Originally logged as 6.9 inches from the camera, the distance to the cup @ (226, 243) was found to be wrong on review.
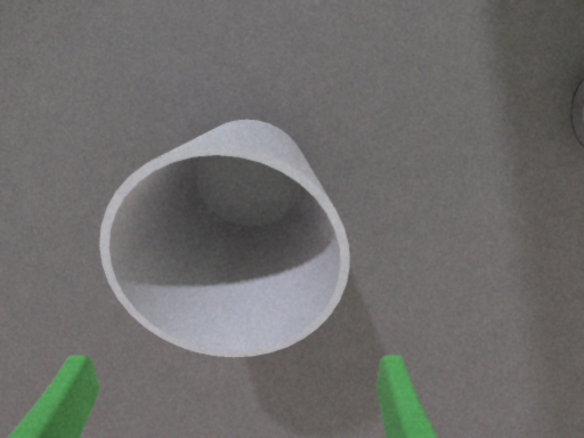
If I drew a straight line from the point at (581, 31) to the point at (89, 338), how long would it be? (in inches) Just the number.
11.6

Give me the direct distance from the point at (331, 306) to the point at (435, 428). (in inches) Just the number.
7.9

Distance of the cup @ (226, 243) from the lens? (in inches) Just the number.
7.9

